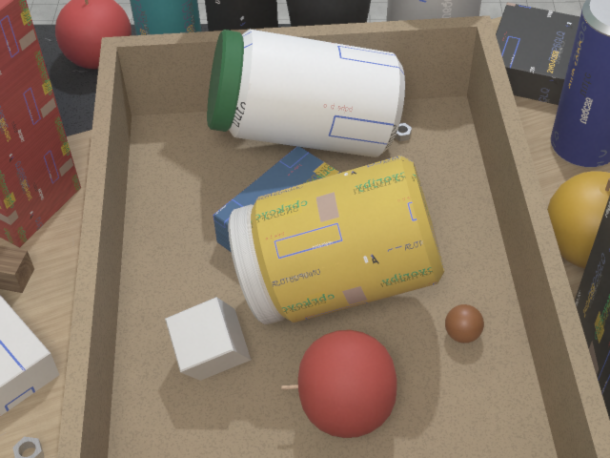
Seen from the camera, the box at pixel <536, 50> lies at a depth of 796 millimeters.
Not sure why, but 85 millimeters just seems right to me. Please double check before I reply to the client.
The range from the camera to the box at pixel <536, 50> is 796 millimeters.
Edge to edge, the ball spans 25 millimeters.
